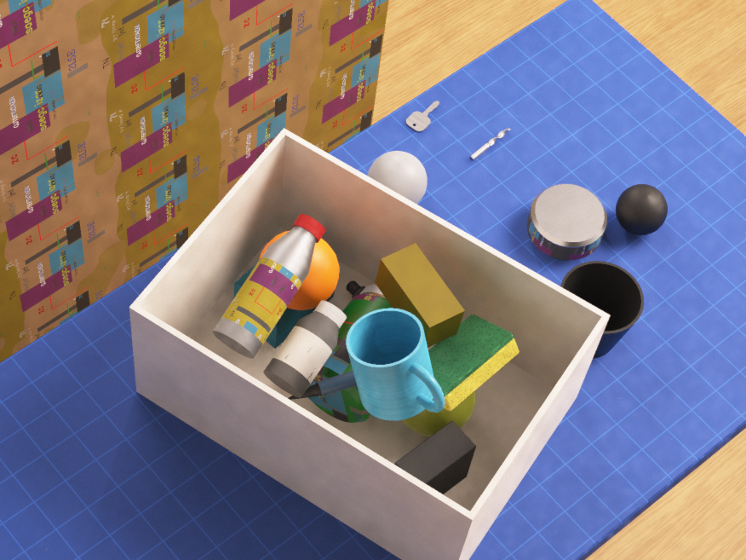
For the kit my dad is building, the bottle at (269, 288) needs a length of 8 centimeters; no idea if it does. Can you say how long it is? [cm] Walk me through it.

Depth ~ 157.5 cm
Endpoints: (230, 348), (314, 219)
Size in the image = sqrt((314 - 230)**2 + (348 - 219)**2) = 154 px
Focal length ~ 1640 px
Physical size = depth * size in the image / focal length = 157.5 * 154 / 1640 = 14.8 cm
